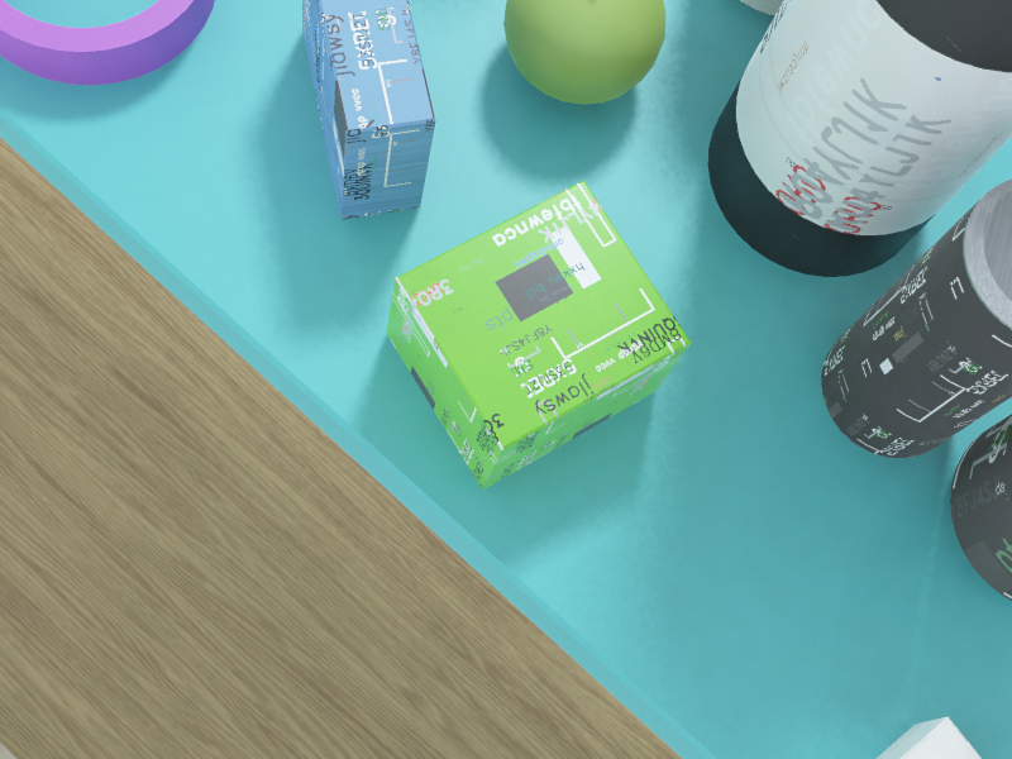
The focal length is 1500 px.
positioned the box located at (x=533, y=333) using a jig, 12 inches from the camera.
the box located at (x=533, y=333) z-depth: 12 inches
